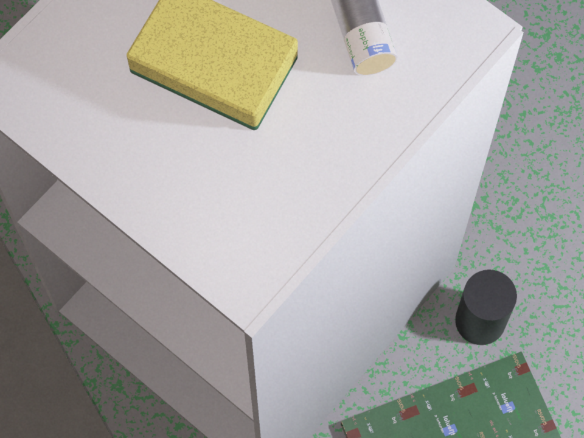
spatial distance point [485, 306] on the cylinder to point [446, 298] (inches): 4
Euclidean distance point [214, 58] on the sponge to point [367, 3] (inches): 4.6
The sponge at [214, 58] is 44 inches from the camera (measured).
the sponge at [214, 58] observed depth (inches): 44
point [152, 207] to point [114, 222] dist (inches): 1.1
